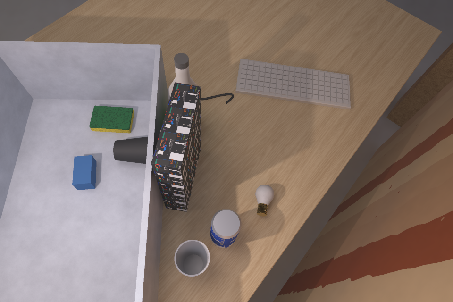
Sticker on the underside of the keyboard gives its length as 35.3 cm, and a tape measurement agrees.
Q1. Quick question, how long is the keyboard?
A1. 35.3 cm.

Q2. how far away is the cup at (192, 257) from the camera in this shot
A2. 78.9 cm.

